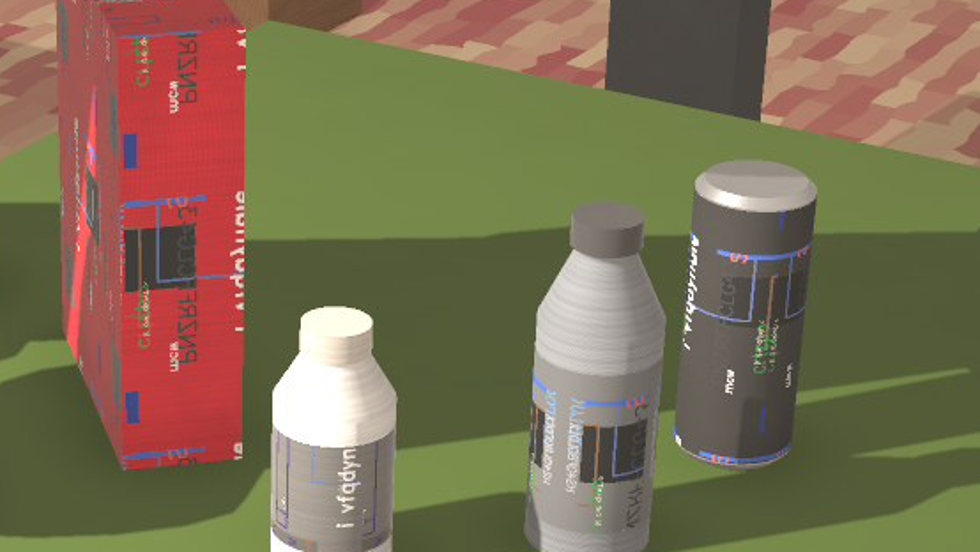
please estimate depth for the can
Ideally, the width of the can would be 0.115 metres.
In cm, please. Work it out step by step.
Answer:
Actual span ≈ 5.2 cm
Endpoints: (685, 309), (803, 319)
Span in pixels = √((803 − 685)² + (319 − 309)²) = 118 px
Focal length ≈ 2840 px
Distance = focal length × actual span / span in pixels = 2840 × 5.2 / 118 = 125.2 cm
